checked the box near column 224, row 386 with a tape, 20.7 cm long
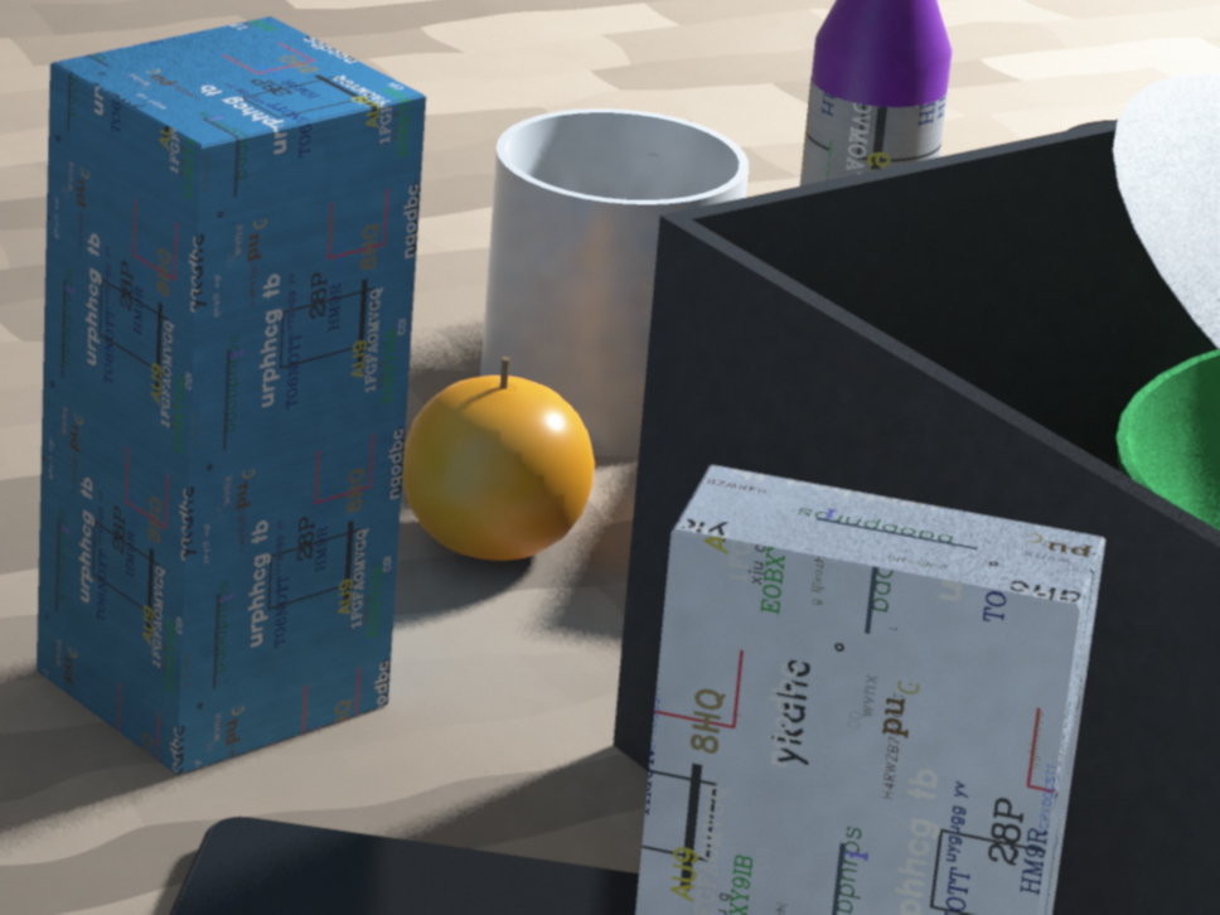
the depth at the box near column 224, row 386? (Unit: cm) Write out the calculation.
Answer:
Actual size ≈ 20.7 cm (given)
Edge pixels: (222, 759), (239, 23)
Size in the image = √((239 - 222)² + (759 - 23)²) = 736 px
Focal length ≈ 4200 px
Depth = focal length × actual size / size in the image = 4200 × 20.7 / 736 = 118.1 cm
